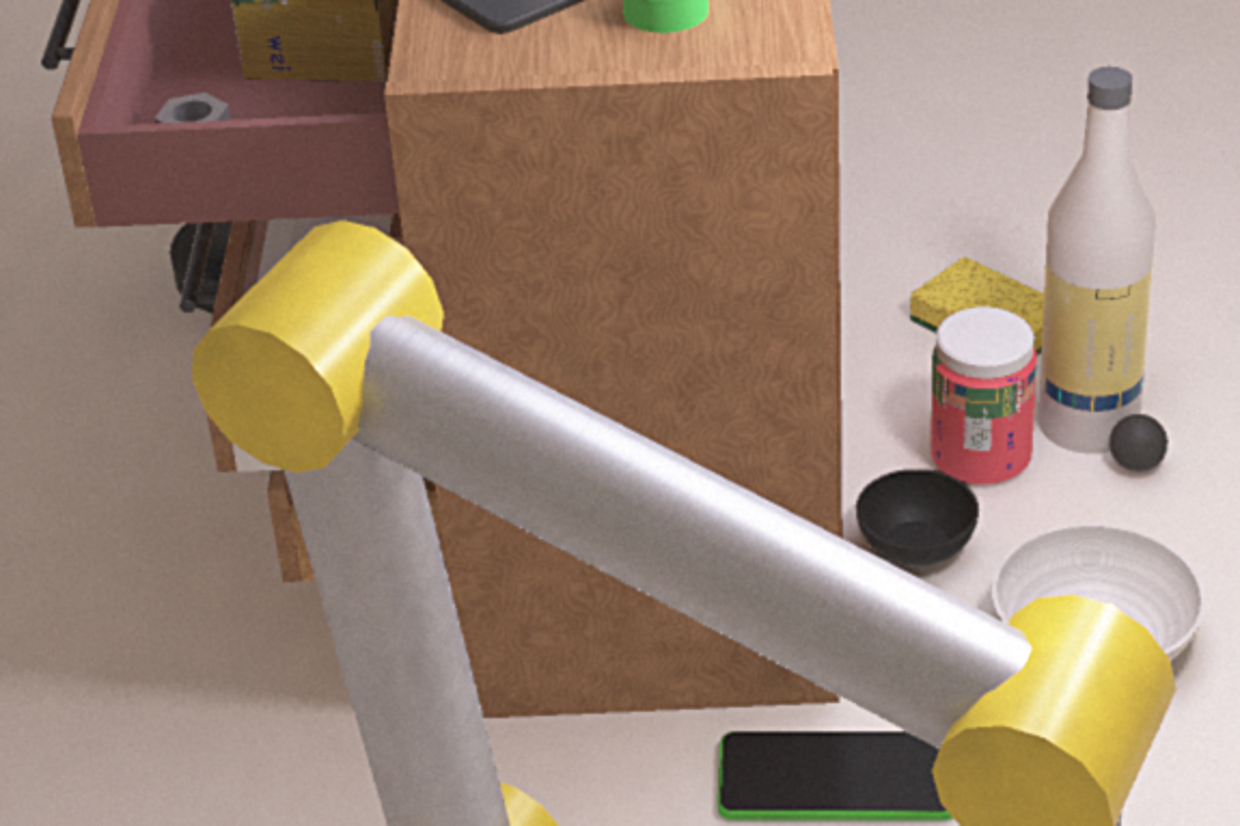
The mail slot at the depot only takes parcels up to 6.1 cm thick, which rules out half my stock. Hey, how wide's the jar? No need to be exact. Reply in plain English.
About 7 cm across.

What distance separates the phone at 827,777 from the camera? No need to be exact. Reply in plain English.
Depth: 166 cm.

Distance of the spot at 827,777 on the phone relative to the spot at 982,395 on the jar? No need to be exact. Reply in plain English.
Just about 32 cm.

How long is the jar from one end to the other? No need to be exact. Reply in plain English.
13 cm or so.

